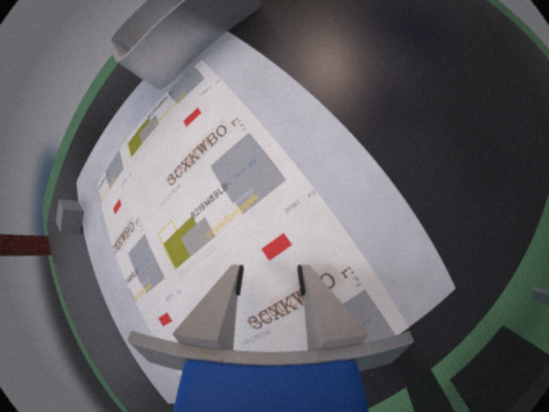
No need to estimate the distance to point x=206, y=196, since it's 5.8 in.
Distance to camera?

5.8 in

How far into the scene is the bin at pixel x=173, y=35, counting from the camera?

5.2 in

